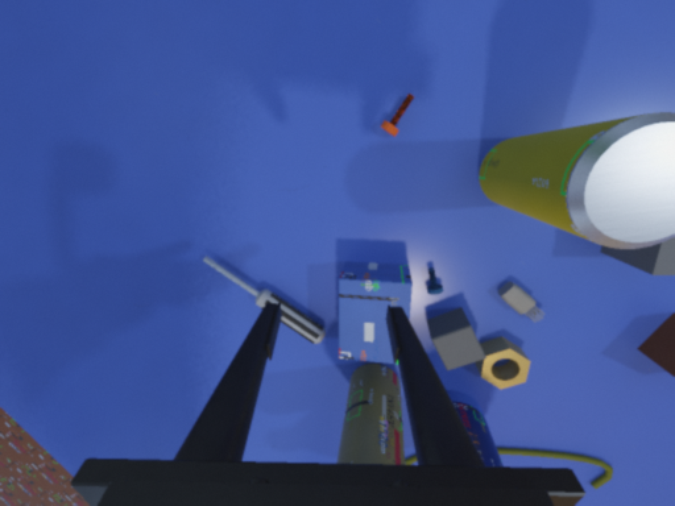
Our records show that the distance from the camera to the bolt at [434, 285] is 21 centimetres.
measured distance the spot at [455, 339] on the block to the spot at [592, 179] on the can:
13.3 centimetres.
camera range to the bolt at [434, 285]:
21 centimetres.
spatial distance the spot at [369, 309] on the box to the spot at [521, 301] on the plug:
10.3 centimetres.
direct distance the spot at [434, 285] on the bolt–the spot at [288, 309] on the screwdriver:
11 centimetres.
